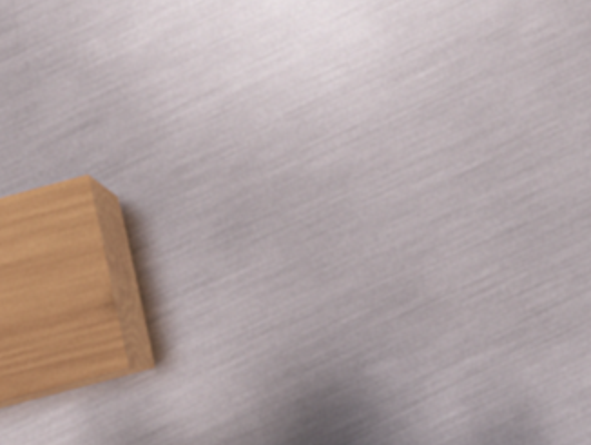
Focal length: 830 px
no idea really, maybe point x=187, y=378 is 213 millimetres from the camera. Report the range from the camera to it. I'd say 188 millimetres.
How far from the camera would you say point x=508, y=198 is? It's roughly 191 millimetres from the lens.
